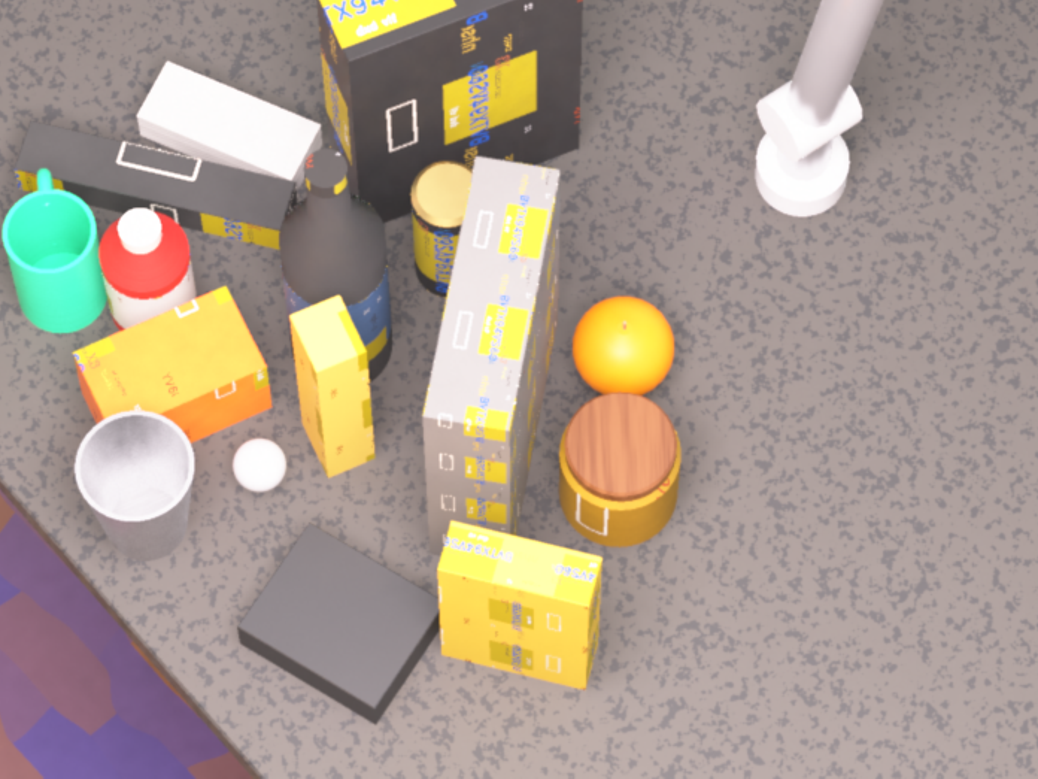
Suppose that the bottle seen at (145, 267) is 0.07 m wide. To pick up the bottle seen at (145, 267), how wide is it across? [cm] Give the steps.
True size = 7.0 cm (your figure)
So the width is 7.0 cm.
